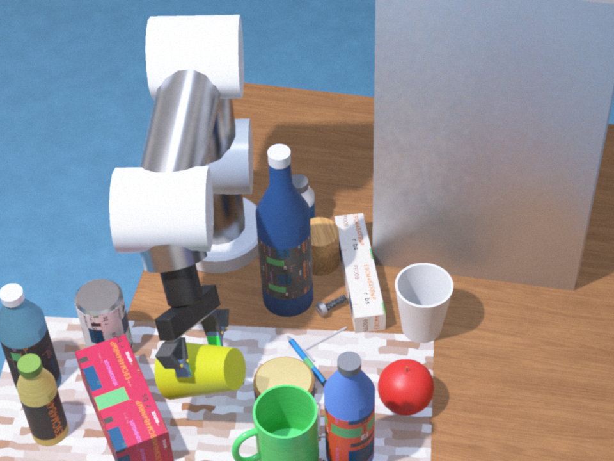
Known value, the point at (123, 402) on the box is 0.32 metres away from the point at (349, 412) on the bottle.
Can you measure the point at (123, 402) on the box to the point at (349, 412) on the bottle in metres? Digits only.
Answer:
0.32
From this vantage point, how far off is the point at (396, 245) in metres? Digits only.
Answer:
1.94
